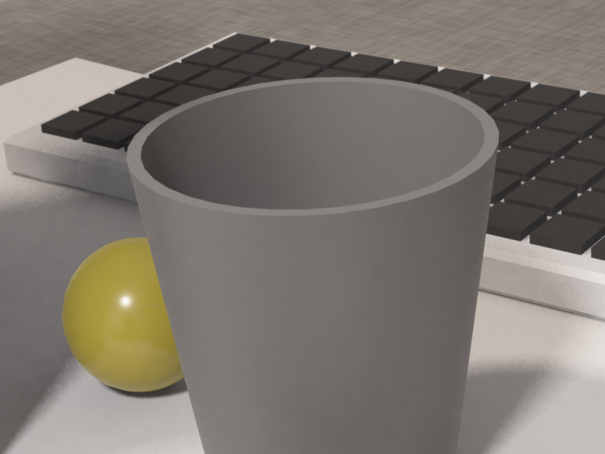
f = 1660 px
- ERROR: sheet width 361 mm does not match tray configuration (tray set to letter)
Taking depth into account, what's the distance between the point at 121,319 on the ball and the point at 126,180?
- 138 mm
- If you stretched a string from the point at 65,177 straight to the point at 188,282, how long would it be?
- 230 mm
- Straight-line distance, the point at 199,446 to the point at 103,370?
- 32 mm
